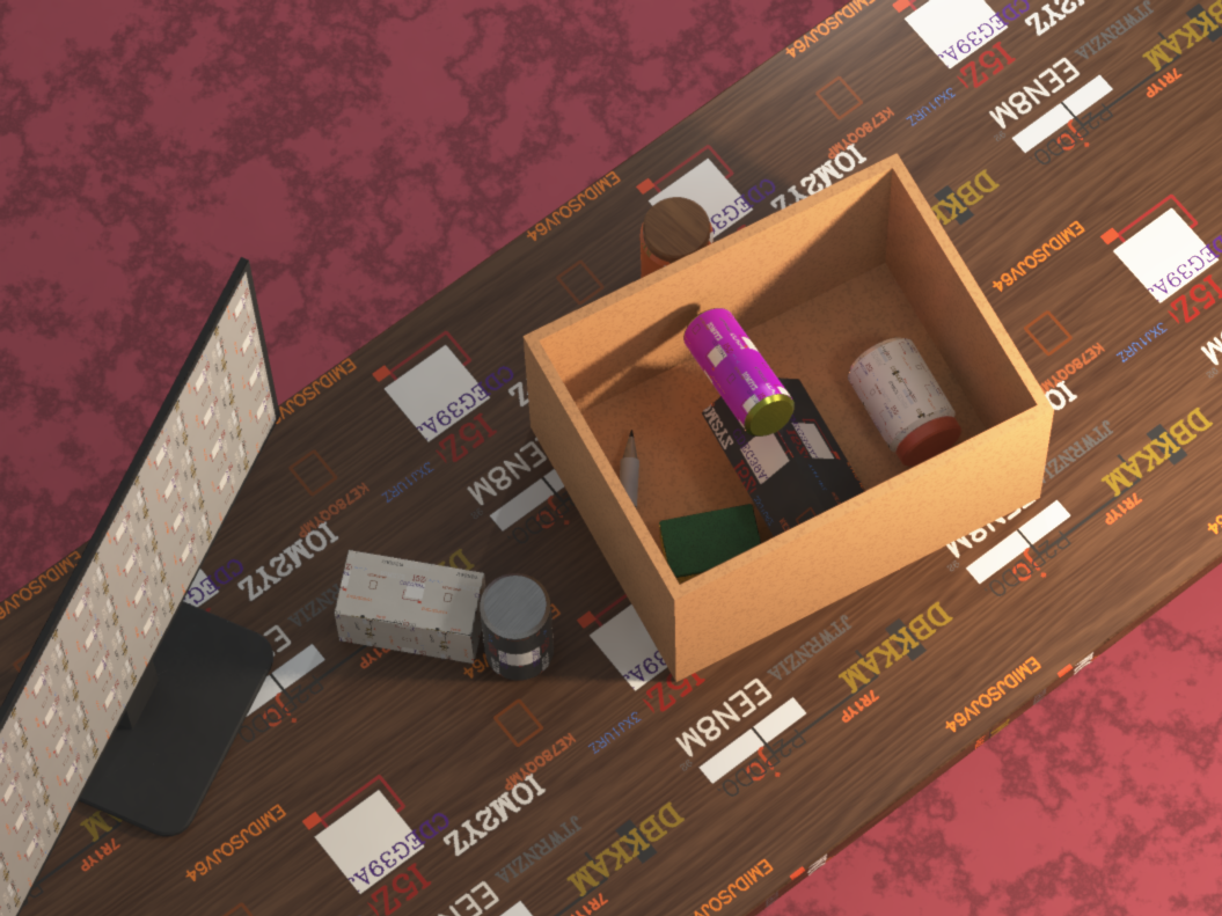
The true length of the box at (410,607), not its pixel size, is 0.14 m.
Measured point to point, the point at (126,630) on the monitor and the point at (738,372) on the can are 0.63 m apart.
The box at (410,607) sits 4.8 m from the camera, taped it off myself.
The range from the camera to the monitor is 4.62 m.
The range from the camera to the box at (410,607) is 4.8 m.
